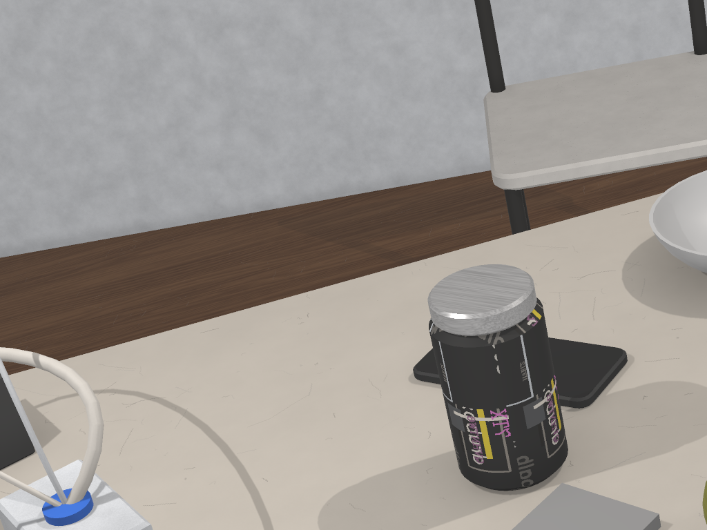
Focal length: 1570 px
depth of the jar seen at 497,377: 0.94 metres.
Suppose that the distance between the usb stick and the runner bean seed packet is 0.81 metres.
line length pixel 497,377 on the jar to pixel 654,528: 0.13 metres.
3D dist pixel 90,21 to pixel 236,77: 0.36 metres.
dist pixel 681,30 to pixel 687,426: 2.72 metres.
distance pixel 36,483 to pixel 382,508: 0.24 metres.
